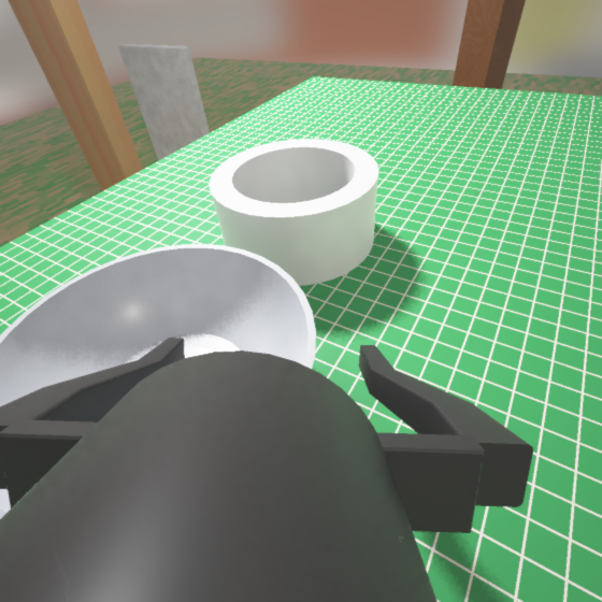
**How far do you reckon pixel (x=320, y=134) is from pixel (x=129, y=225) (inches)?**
Approx. 8.7 inches

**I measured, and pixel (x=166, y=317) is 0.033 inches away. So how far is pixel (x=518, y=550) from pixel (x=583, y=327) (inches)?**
Approx. 4.6 inches

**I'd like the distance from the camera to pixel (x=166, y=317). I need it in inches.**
I think there's been a mix-up: it looks like 7.7 inches, not 0.033 inches.

